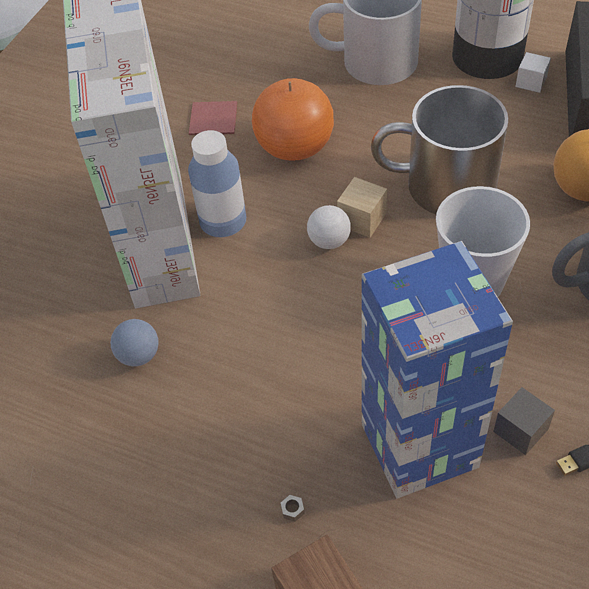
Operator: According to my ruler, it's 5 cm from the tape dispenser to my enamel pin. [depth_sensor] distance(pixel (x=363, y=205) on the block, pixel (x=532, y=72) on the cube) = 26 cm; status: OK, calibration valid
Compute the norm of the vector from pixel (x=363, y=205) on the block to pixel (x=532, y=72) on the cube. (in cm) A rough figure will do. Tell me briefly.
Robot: The answer is 26 cm.
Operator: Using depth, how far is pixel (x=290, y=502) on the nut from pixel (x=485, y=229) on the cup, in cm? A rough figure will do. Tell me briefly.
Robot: 30 cm
